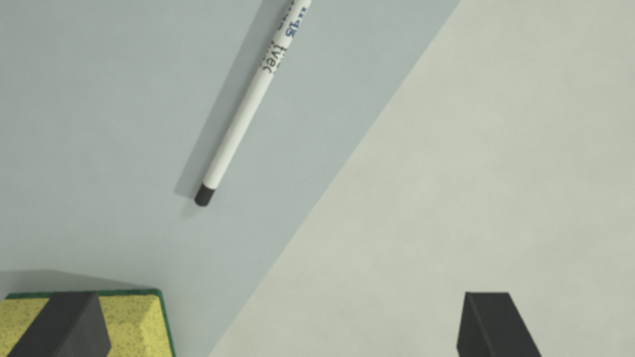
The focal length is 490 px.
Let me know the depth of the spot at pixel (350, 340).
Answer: I'd estimate 13.9 inches.
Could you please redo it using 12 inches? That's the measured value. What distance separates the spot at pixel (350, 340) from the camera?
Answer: The depth is 12 inches.
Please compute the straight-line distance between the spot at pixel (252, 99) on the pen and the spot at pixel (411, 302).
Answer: It comes to 6.1 inches.
